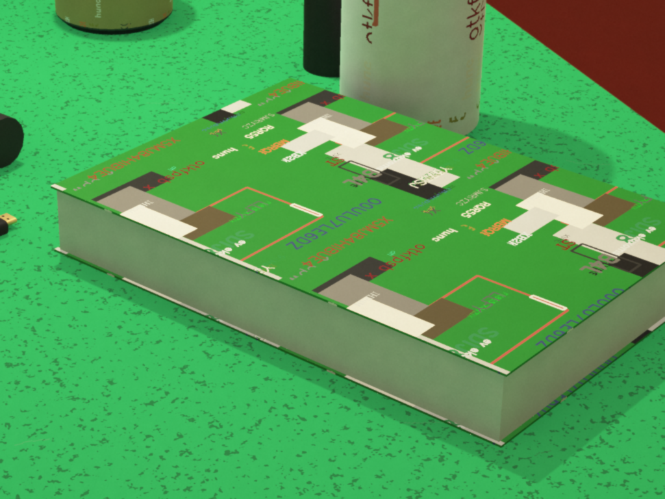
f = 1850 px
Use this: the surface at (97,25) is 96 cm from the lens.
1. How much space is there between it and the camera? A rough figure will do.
96 cm
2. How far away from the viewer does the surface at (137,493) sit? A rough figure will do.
61 cm
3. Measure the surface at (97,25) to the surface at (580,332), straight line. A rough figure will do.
39 cm
